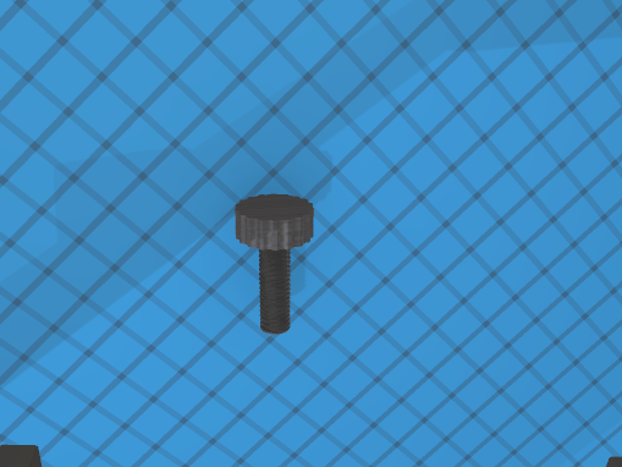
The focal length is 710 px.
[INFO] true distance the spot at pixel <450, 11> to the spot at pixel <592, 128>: 0.054 m
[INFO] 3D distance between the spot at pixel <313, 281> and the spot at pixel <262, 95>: 0.053 m
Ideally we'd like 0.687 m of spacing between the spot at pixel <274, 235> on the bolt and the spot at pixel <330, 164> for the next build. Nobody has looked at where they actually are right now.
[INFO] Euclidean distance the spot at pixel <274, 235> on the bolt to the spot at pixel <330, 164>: 0.028 m
